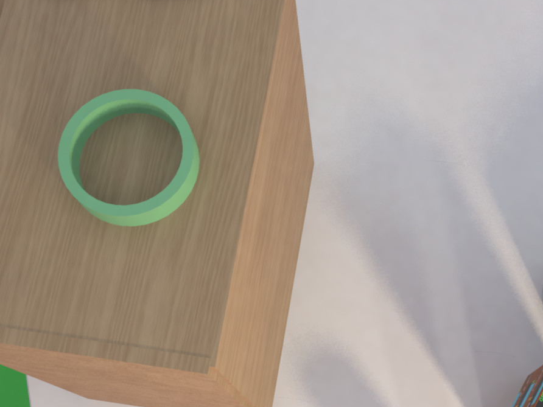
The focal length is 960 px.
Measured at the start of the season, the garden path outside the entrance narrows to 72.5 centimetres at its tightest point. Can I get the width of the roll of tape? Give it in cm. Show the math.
Distance from the camera ≈ 64.6 cm
Edges: (68, 188), (189, 127)
Span in the image = √((189 - 68)² + (188 - 127)²) = 136 px
Actual span = distance from the camera × span in the image / focal length = 64.6 × 136 / 960 = 9.2 cm
